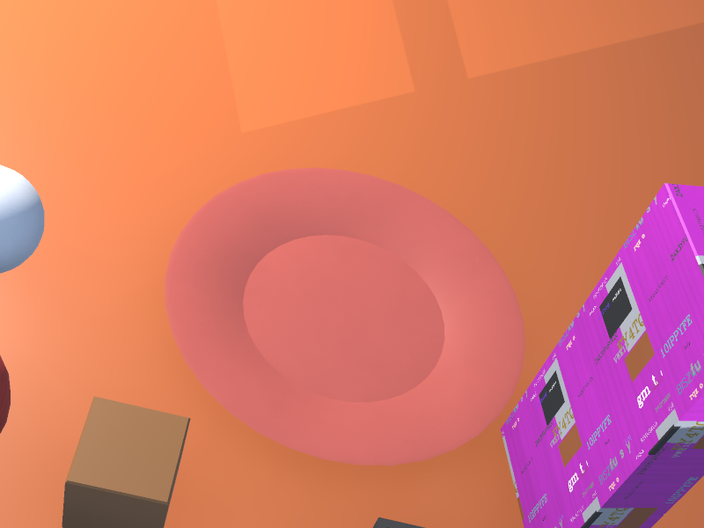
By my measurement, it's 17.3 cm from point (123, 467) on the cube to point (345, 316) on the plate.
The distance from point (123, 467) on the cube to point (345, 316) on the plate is 17.3 cm.
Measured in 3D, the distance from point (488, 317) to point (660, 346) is 18.5 cm.
